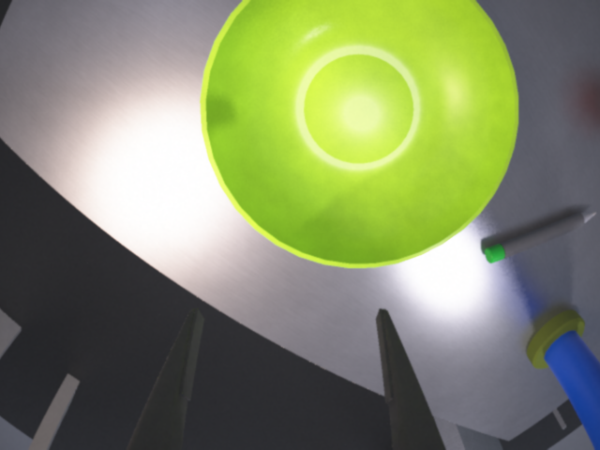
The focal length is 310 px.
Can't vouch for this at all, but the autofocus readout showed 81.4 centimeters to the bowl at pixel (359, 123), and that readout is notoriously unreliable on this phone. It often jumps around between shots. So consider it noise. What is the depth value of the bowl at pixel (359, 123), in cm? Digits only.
18.6
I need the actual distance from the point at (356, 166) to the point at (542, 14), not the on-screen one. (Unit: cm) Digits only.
19.5
